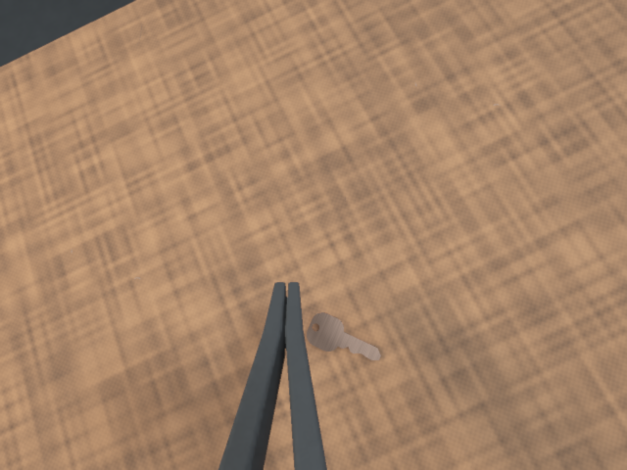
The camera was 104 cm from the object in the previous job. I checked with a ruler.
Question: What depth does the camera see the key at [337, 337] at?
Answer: ~16.2 cm.

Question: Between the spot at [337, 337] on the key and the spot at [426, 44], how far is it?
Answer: ~18.7 cm.

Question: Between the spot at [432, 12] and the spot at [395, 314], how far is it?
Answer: ~19.2 cm.

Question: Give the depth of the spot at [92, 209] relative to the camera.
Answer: ~19.3 cm.

